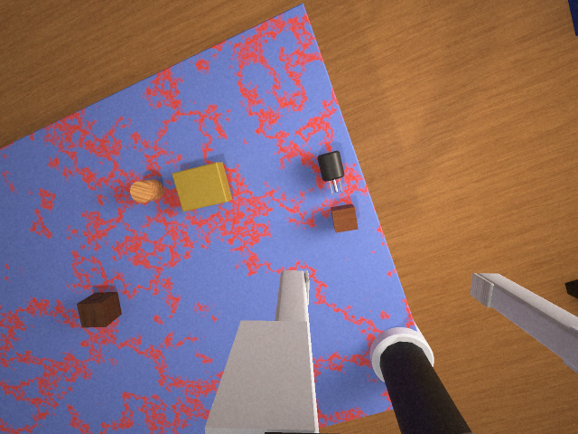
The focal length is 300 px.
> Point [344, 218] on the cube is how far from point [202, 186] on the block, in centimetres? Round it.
20 centimetres
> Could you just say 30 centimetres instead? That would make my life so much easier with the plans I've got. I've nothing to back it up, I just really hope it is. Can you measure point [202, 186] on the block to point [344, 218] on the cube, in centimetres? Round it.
20 centimetres
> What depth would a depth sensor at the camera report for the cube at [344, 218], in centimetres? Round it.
40 centimetres
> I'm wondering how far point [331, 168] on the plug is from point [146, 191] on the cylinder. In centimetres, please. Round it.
25 centimetres
